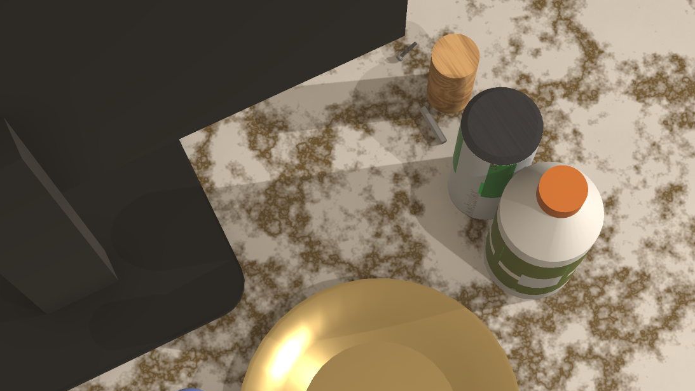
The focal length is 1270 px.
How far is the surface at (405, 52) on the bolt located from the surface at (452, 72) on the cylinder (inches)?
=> 3.3 inches.
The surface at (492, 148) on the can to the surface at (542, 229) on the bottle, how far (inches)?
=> 2.4 inches.
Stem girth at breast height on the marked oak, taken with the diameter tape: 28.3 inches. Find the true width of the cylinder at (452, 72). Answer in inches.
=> 1.3 inches.
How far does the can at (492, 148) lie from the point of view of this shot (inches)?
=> 31.7 inches.
